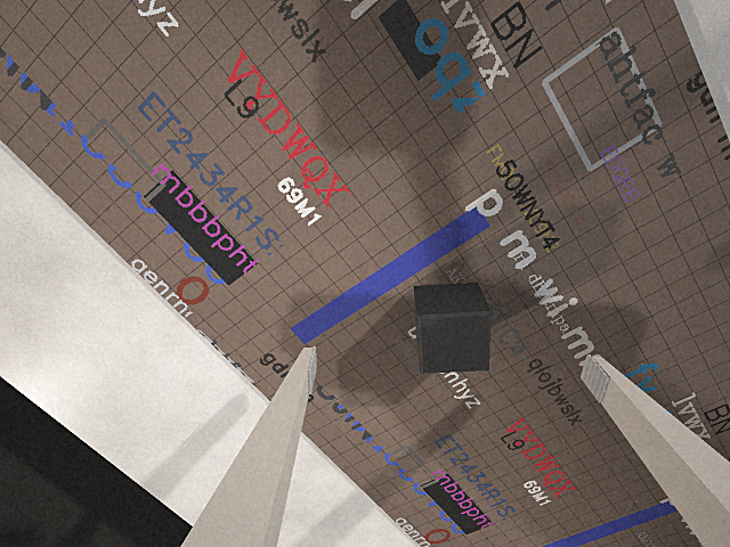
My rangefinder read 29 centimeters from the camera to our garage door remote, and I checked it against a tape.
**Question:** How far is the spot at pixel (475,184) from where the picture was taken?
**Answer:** Approx. 15.7 centimeters.

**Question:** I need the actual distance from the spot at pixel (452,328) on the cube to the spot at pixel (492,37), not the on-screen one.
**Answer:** Approx. 10.4 centimeters.

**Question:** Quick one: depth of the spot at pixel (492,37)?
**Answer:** Approx. 13.7 centimeters.

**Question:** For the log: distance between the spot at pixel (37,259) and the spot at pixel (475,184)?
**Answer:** Approx. 19.9 centimeters.

